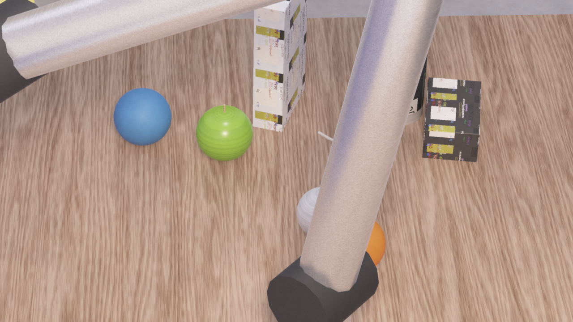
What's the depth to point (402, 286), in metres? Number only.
1.85
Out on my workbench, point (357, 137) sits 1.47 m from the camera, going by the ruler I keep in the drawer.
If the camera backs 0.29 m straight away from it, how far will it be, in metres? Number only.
1.76
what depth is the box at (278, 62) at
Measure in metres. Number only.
1.96
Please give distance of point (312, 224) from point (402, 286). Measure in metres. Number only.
0.27
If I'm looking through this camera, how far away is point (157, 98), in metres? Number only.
1.96
